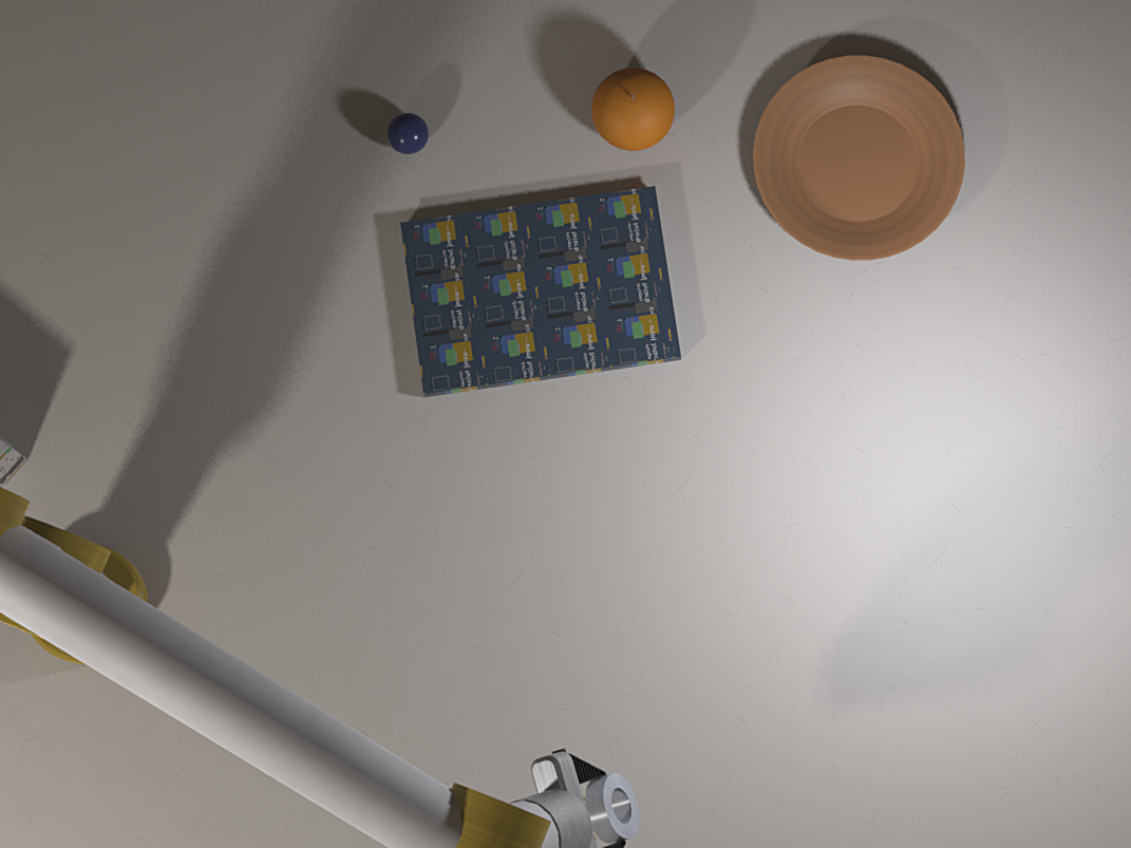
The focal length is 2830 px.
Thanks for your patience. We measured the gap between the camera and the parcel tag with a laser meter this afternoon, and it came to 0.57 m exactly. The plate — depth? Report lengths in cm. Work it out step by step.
True span ≈ 20.0 cm
Endpoints: (784, 84), (932, 232)
Apparent span = √((932 - 784)² + (232 - 84)²) = 209 px
Depth = focal length × true span / apparent span = 2830 × 20.0 / 209 = 270.8 cm
